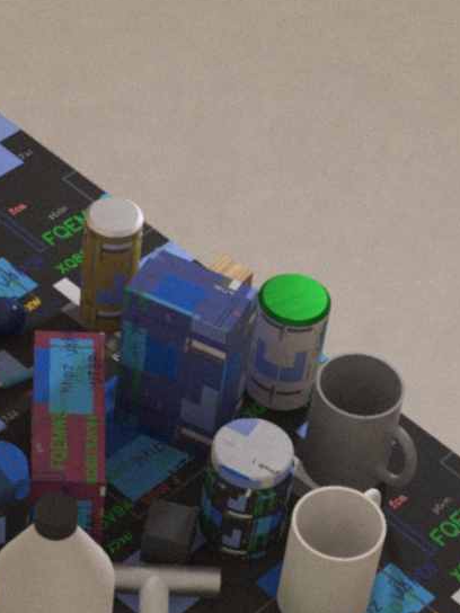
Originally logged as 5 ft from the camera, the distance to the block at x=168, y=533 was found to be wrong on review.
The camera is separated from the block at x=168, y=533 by 6 ft.
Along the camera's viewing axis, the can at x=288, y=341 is 6 ft out.
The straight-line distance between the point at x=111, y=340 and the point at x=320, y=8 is 6 ft.
